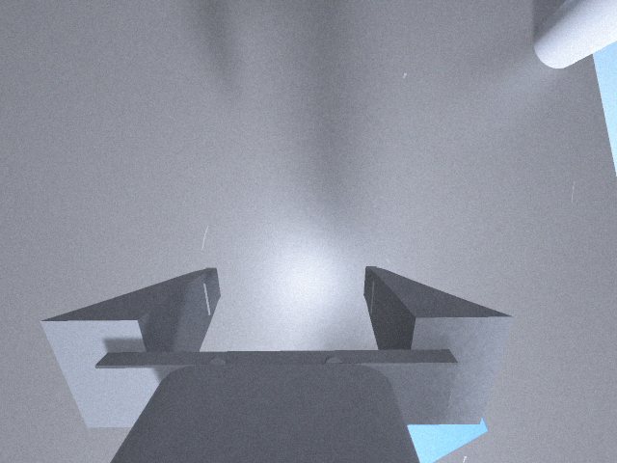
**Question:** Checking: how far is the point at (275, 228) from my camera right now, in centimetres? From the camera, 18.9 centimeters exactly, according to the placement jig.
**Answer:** 18.9 centimeters

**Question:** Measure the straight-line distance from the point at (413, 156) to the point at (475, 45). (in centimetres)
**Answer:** 11.7 centimeters

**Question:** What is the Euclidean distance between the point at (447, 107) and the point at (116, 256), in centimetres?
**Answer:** 28.6 centimeters

